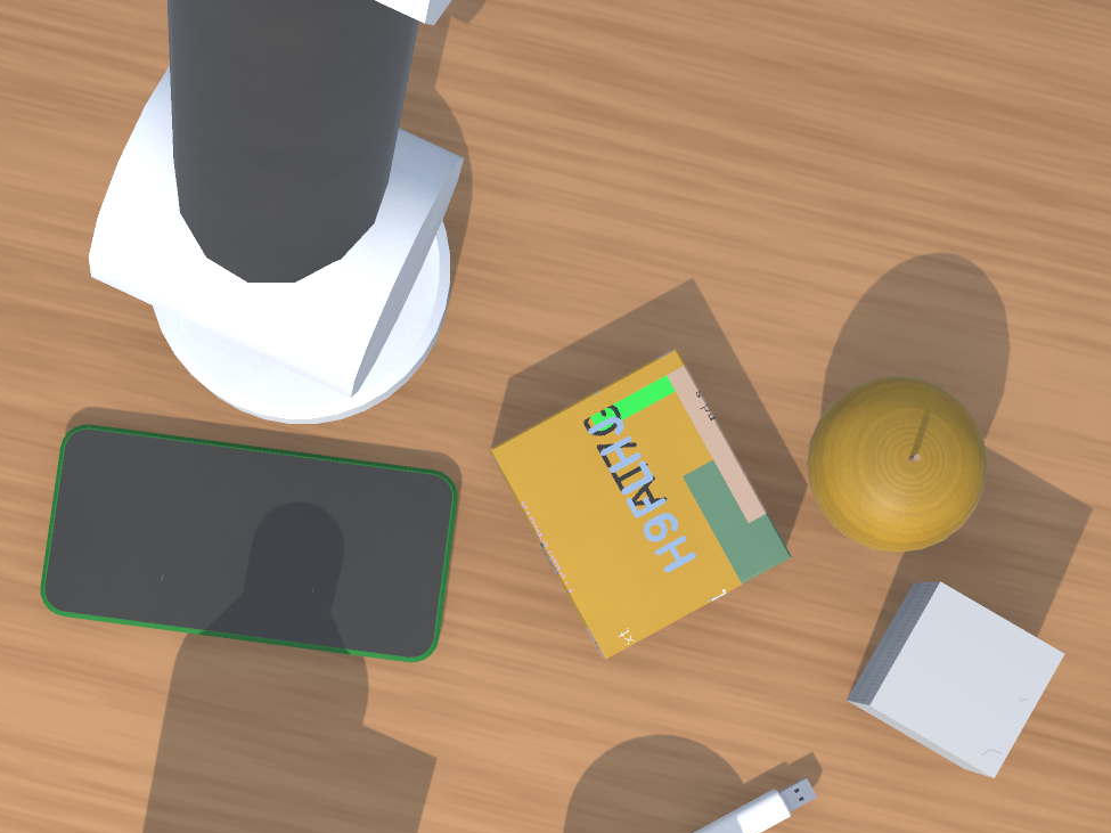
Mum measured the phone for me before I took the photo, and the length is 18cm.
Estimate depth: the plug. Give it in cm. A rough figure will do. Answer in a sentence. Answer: The camera is 111cm from the plug.
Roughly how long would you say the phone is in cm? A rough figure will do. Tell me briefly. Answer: 18cm end to end.
